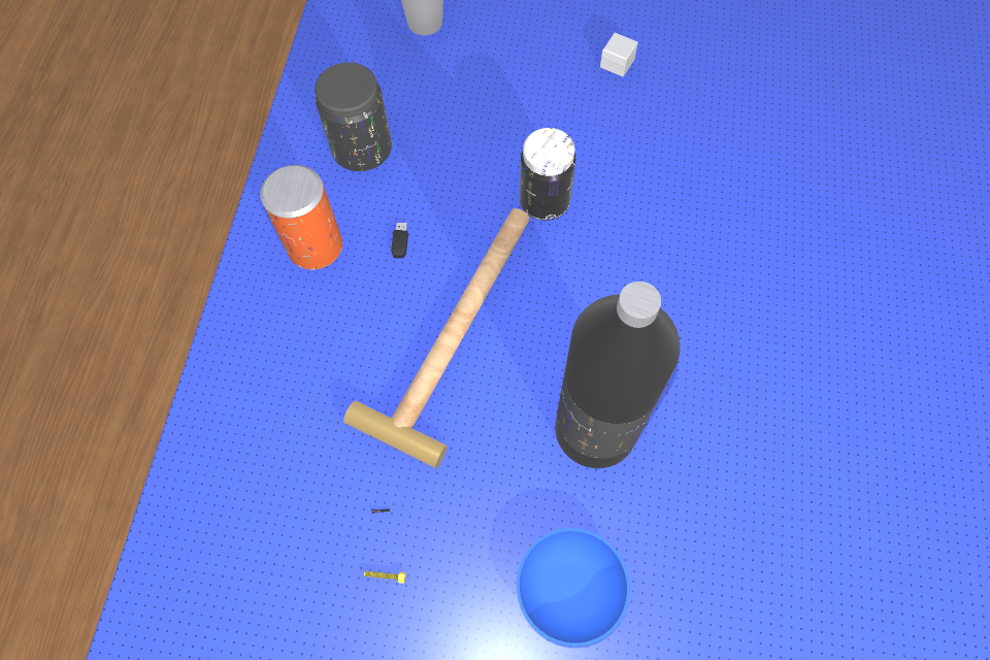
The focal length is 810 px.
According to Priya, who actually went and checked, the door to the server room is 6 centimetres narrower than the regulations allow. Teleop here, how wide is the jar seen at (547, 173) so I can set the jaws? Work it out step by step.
Depth ~ 90.0 cm
Endpoints: (520, 172), (572, 175)
Size in the image = sqrt((572 - 520)**2 + (175 - 172)**2) = 52 px
Physical size = depth * size in the image / focal length = 90.0 * 52 / 810 = 5.8 cm
